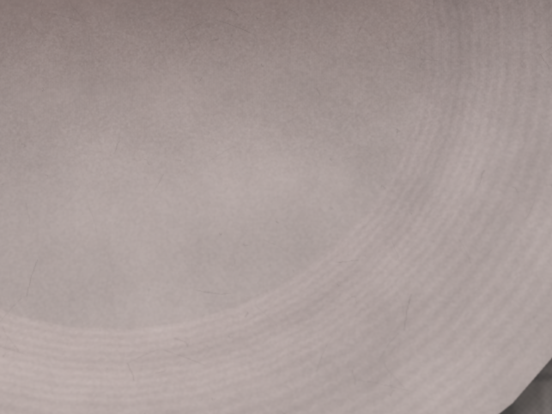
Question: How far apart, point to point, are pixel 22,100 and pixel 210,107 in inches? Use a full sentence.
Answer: From pixel 22,100 to pixel 210,107 it is 1.5 inches.

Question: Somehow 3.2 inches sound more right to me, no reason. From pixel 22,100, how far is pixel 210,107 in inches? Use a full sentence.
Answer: A string stretched from pixel 22,100 to pixel 210,107 would measure 1.5 inches.

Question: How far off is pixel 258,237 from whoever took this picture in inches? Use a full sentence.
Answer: The distance from the camera to pixel 258,237 is 11.4 inches.

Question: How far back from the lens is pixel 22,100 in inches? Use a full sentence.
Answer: Seen from the camera, pixel 22,100 lies at a depth of 11.8 inches.

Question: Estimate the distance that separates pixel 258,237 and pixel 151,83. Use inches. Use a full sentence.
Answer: The direct distance between pixel 258,237 and pixel 151,83 works out to 1.6 inches.

